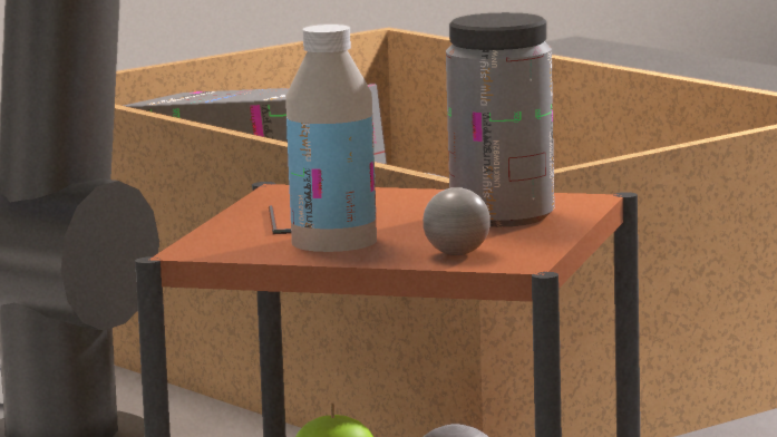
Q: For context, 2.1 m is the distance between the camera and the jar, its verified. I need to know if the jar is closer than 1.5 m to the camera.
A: no
